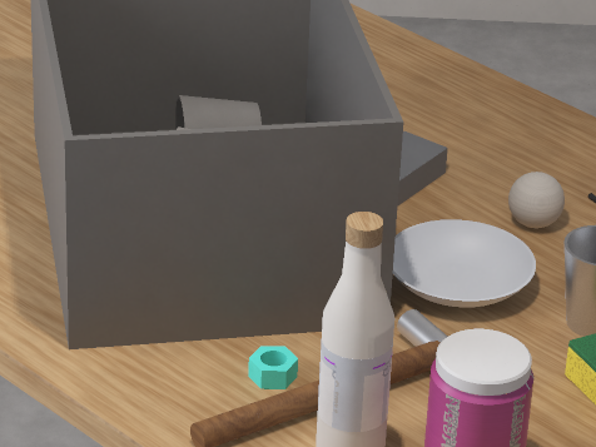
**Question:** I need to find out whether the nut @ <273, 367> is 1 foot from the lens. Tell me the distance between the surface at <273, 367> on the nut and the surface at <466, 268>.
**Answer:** I get 1 foot.

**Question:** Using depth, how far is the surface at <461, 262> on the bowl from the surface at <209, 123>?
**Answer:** Somewhere around 1 foot.

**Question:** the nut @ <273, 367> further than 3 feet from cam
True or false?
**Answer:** True.

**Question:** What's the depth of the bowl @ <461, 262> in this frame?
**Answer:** Depth: 7 feet.

